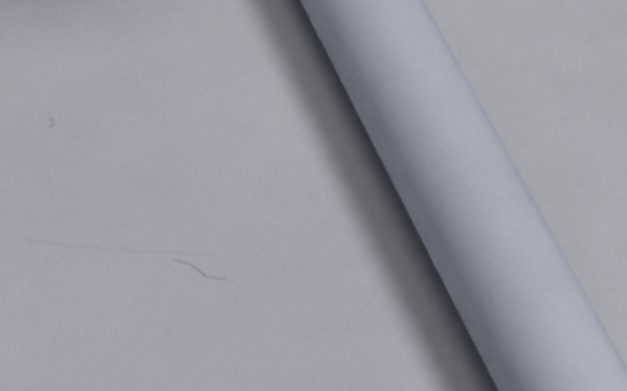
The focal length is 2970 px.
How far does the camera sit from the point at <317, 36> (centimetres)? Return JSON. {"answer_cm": 69.3}
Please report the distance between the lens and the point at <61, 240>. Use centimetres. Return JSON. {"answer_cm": 64.5}
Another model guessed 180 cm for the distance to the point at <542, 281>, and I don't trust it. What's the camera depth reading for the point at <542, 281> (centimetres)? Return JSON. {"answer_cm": 60.2}
